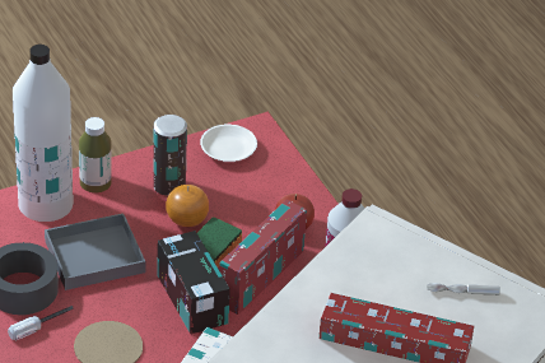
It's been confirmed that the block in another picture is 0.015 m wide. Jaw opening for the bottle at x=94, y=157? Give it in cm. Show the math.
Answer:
Distance from the camera ≈ 335.5 cm
Opposite edges: (79, 154), (111, 154)
Apparent span = 111 - 79 = 32 px
Focal length ≈ 2100 px
True span = distance from the camera × apparent span / focal length = 335.5 × 32 / 2100 = 5.1 cm
